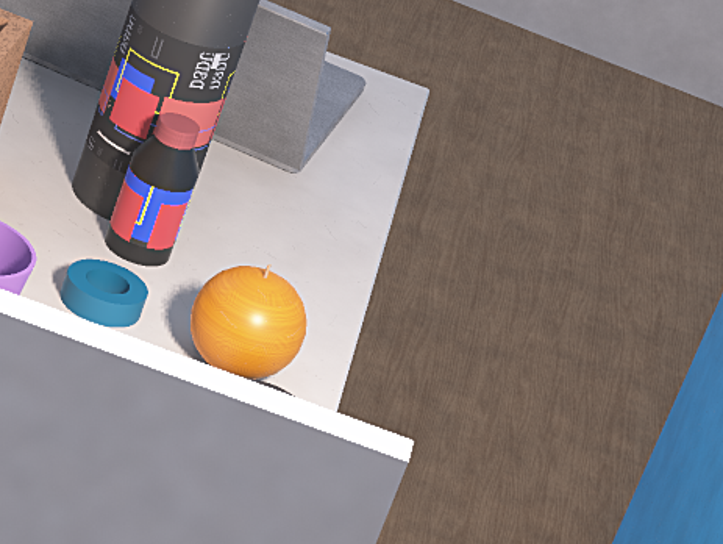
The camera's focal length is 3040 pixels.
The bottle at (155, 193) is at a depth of 2.2 m.
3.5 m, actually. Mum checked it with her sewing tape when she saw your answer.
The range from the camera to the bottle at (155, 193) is 3.5 m.
